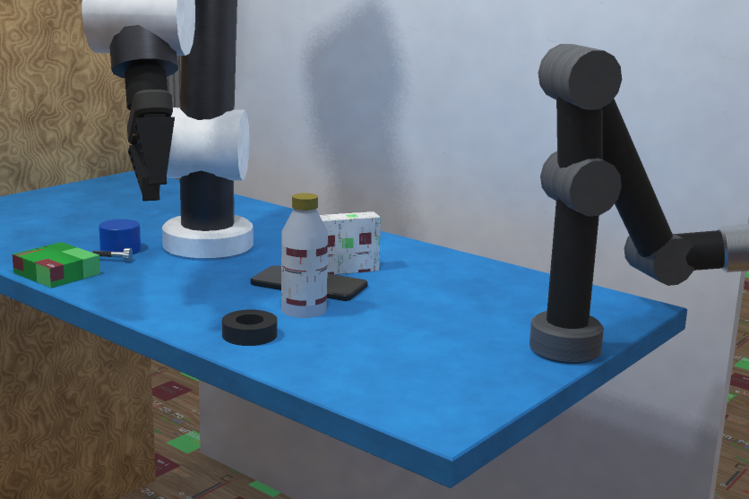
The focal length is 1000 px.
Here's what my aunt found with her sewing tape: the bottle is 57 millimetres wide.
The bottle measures 57 millimetres across.
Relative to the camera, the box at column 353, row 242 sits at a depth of 1419 millimetres.
